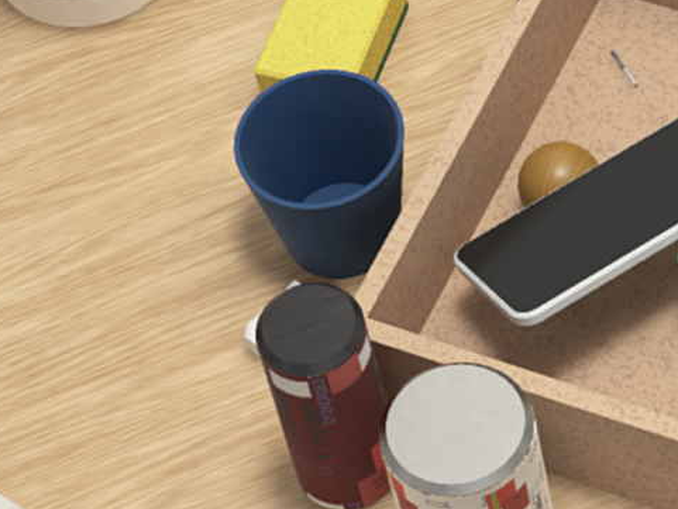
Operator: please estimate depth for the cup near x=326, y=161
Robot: around 196 centimeters
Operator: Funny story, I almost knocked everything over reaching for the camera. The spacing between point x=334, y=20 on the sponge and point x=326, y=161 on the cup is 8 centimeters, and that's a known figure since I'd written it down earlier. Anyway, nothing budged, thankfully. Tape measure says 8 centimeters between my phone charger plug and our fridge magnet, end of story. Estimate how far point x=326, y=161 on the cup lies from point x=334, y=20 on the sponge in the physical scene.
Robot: 8 centimeters
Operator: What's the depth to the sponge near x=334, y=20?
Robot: around 187 centimeters
